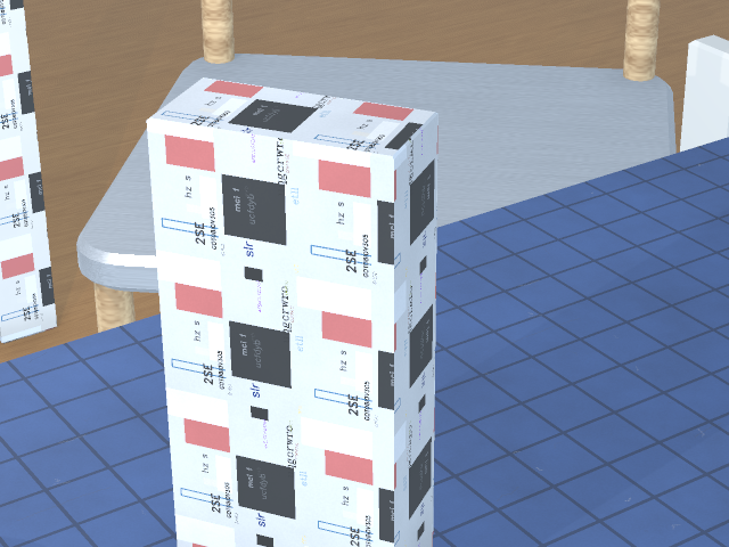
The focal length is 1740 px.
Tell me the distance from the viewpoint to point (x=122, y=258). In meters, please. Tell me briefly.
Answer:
The distance between the lens and point (x=122, y=258) is 1.242 m.
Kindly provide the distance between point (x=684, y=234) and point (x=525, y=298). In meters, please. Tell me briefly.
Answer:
Taking depth into account, point (x=684, y=234) and point (x=525, y=298) are 0.112 m apart.
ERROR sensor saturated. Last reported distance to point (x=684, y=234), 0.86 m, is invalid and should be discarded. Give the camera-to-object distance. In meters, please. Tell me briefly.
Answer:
The camera sees point (x=684, y=234) at a depth of 0.908 m.
